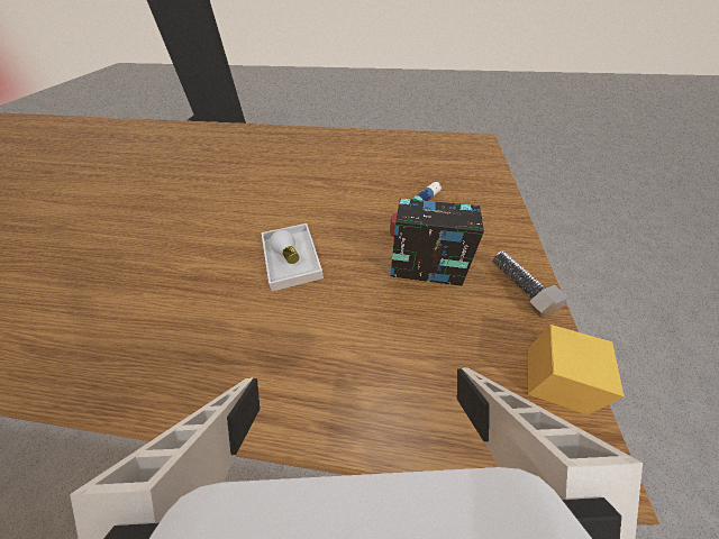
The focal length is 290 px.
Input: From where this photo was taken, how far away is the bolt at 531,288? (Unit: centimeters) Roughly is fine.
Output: 32
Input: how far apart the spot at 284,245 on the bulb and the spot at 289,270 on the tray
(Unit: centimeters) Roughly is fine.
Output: 3
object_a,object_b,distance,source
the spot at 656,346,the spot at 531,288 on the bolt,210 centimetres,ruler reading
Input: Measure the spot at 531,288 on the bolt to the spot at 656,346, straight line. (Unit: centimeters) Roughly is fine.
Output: 210
